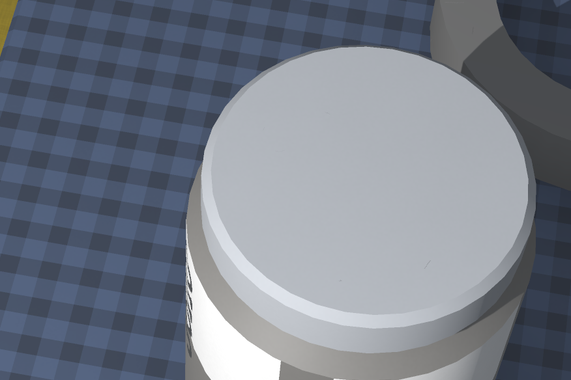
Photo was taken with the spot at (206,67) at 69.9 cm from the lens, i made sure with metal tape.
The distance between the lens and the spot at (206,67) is 69.9 cm.
